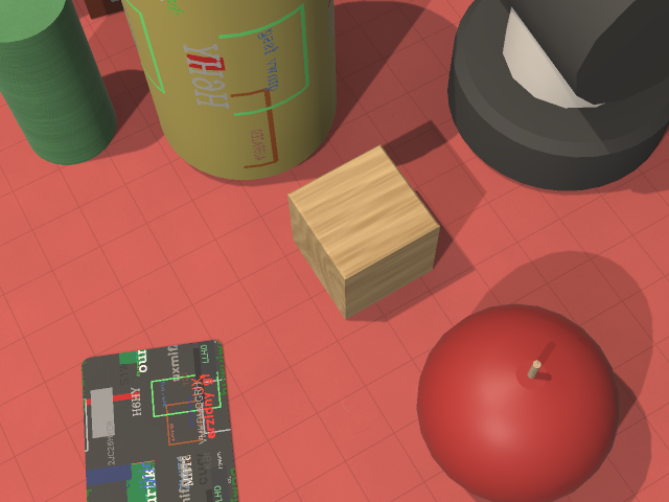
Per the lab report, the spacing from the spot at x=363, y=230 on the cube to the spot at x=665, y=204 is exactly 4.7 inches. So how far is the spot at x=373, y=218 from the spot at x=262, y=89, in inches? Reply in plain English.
Straight line: 2.1 inches.

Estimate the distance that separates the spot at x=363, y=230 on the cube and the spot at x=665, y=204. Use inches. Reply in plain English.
It comes to 4.7 inches.

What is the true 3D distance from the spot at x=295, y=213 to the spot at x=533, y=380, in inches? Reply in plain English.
It comes to 3.9 inches.

